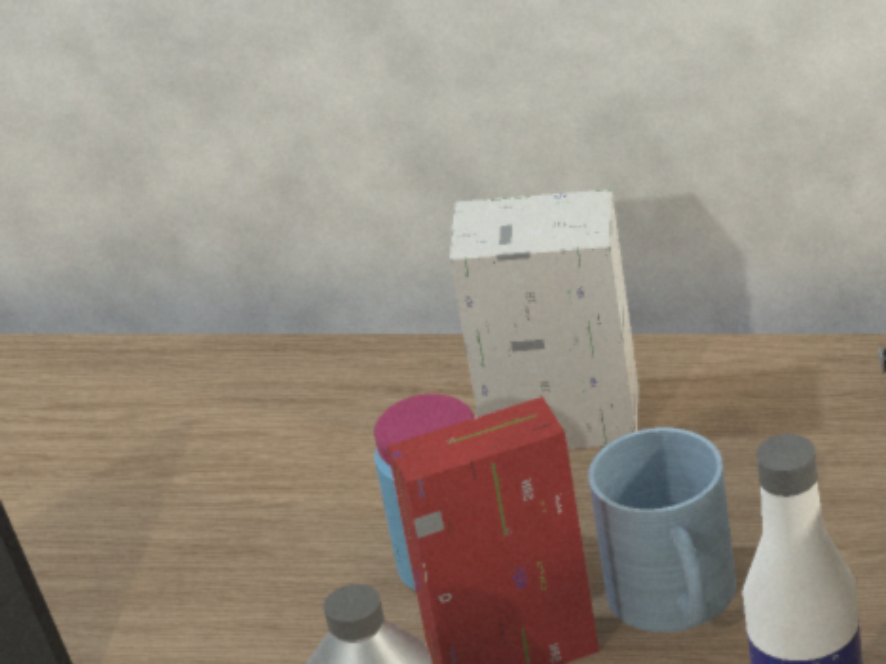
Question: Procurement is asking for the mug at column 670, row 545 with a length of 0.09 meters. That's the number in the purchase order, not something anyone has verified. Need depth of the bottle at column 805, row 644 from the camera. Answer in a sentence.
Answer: The range from the camera to the bottle at column 805, row 644 is 1.68 meters.

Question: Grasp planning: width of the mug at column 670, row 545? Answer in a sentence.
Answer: The true width of the mug at column 670, row 545 is 0.08 meters.

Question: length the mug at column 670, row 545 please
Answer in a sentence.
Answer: The overall length of the mug at column 670, row 545 works out to 0.12 meters.

